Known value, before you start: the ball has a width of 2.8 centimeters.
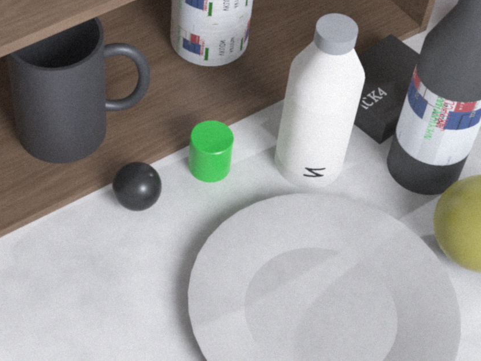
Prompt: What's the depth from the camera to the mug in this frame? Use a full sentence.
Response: The depth at the mug is 56.8 centimeters.

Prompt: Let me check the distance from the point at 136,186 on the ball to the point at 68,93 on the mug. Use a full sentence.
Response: Taking depth into account, the point at 136,186 on the ball and the point at 68,93 on the mug are 6.6 centimeters apart.

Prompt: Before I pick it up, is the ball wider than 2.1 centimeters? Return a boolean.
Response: true

